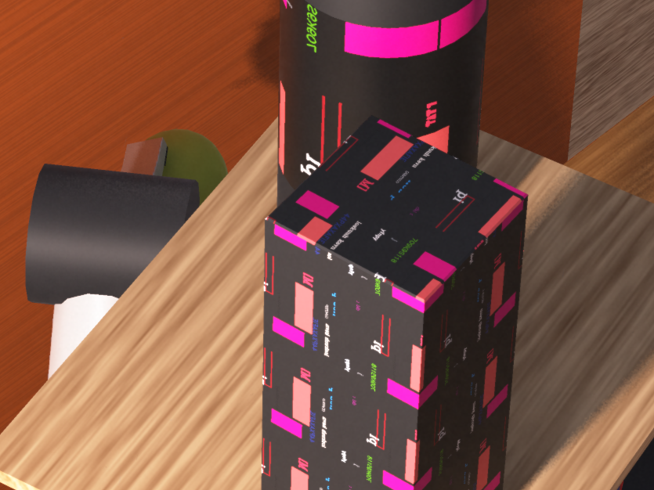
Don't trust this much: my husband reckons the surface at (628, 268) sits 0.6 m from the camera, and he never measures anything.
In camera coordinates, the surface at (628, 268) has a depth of 1.6 m.
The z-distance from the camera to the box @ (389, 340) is 1.4 m.
